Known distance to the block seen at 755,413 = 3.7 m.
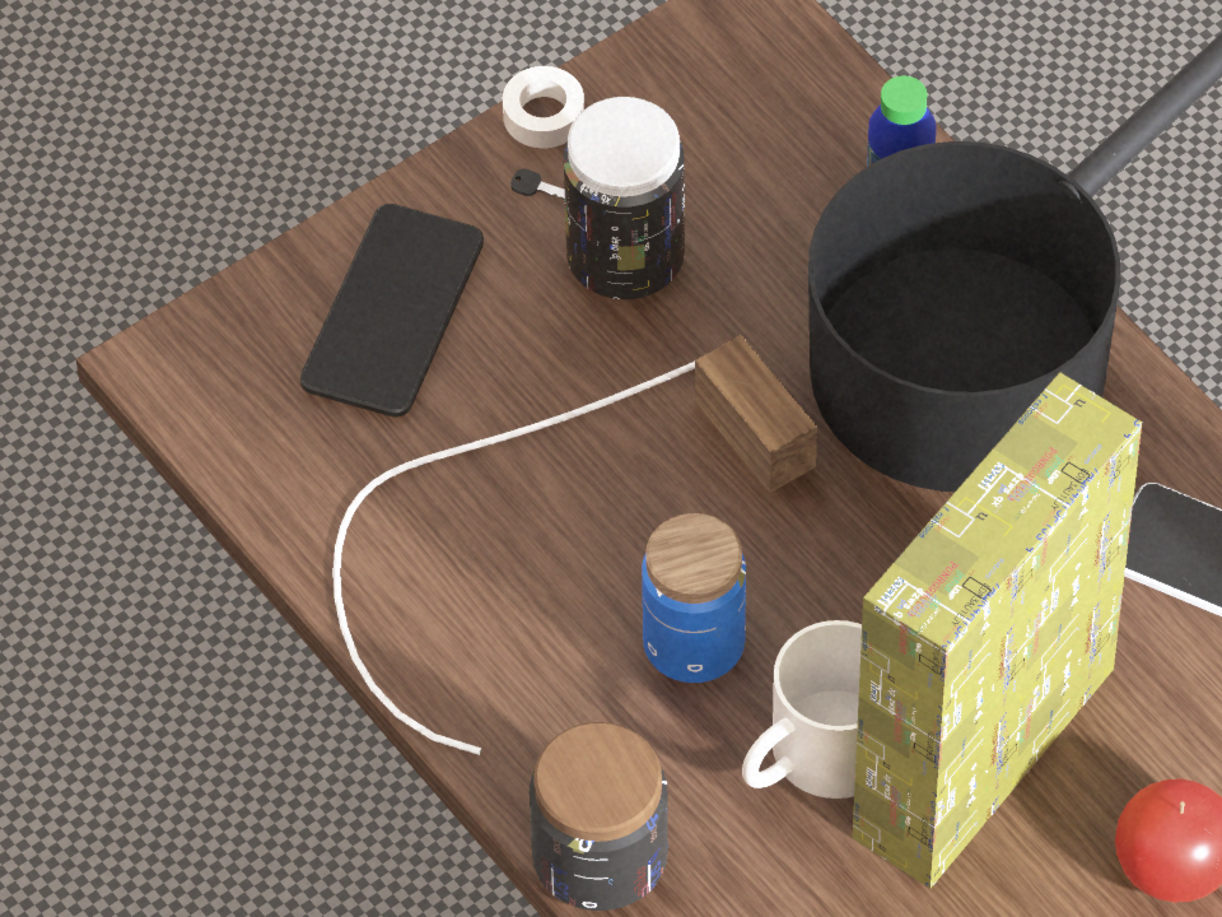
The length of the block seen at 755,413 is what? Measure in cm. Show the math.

Depth ≈ 370.0 cm (your figure)
Edge pixels: (707, 354), (804, 473)
Span in the image = √((804 - 707)² + (473 - 354)²) = 154 px
Focal length ≈ 5720 px
Physical span = depth × span in the image / focal length = 370.0 × 154 / 5720 = 10.0 cm
